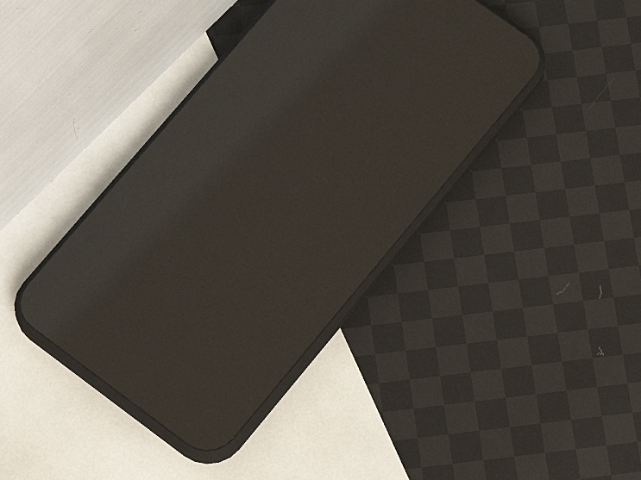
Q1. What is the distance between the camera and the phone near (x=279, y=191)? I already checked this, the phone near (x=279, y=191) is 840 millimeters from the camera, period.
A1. 840 millimeters

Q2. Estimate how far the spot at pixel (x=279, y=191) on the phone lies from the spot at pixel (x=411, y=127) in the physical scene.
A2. 42 millimeters

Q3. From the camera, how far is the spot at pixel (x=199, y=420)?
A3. 816 millimeters

